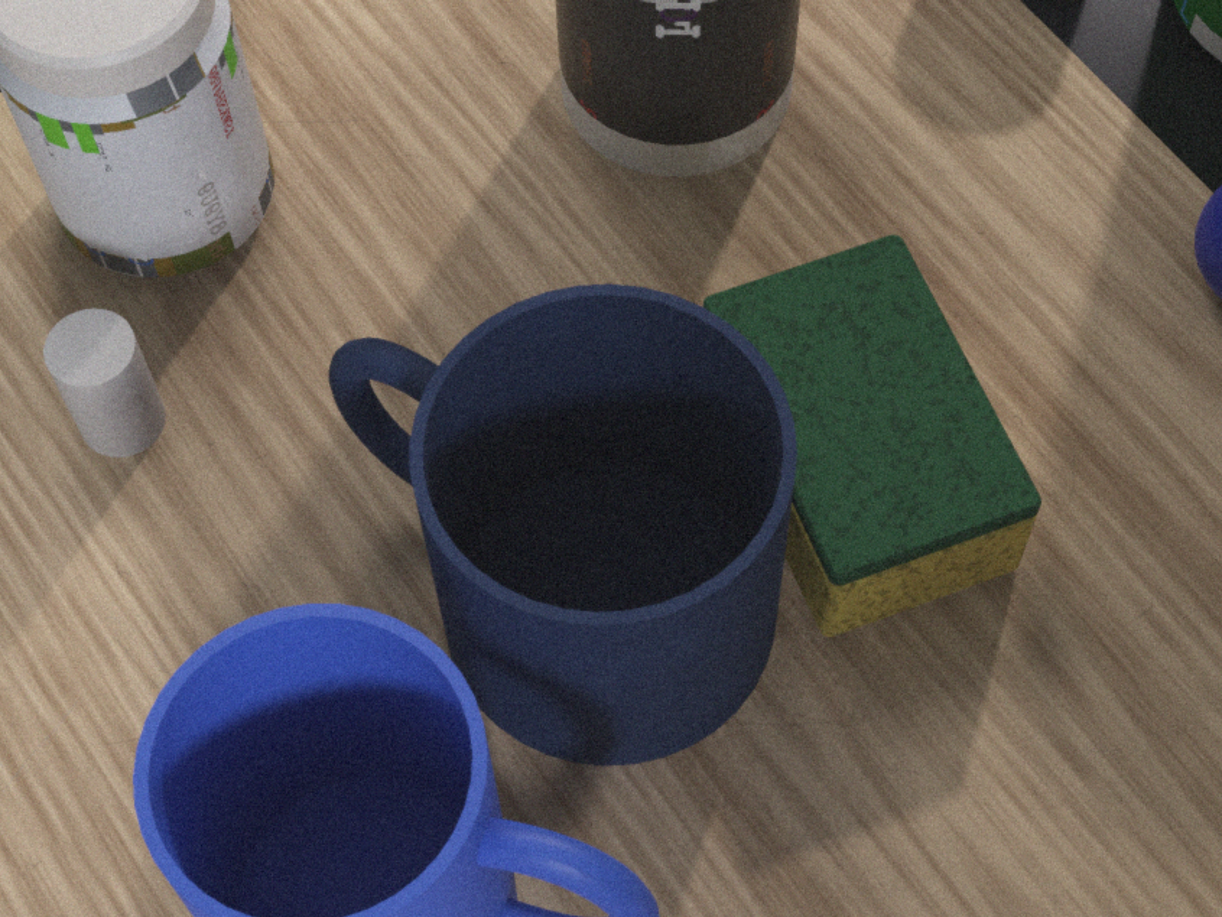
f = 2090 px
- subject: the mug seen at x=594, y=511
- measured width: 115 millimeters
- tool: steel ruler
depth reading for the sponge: 682 millimeters
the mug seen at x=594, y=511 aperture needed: 115 millimeters
